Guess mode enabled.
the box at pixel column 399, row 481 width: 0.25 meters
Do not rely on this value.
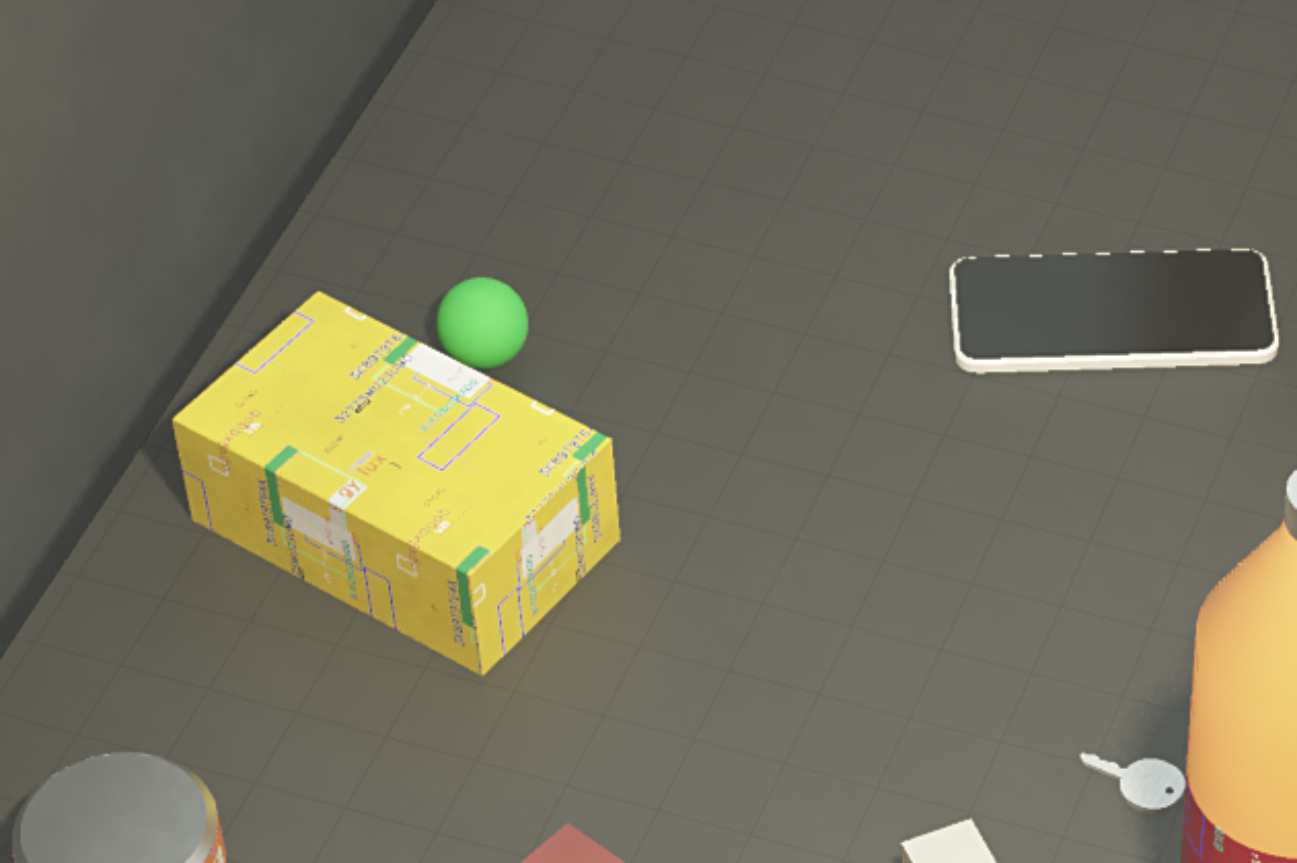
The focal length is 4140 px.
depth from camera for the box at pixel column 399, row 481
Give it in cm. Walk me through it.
Physical span: about 11.8 cm
Opposite edges: (334, 594), (458, 362)
Span in the image = sqrt((458 - 334)^2 + (594 - 362)^2) = 263 px
Distance from the camera = focal length * physical span / span in the image = 4140 * 11.8 / 263 = 185.7 cm
